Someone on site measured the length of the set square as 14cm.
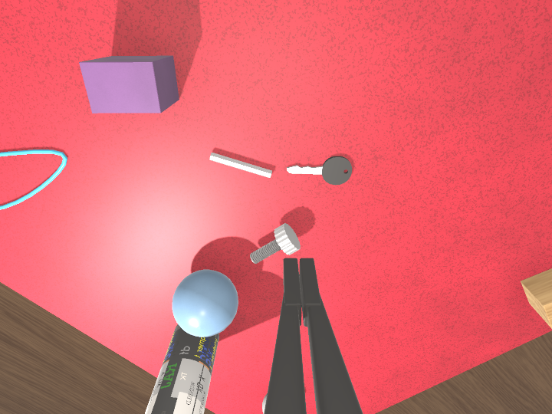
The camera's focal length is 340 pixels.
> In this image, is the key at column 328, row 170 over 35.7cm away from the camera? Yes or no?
No
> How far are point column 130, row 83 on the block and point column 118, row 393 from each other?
224.7cm
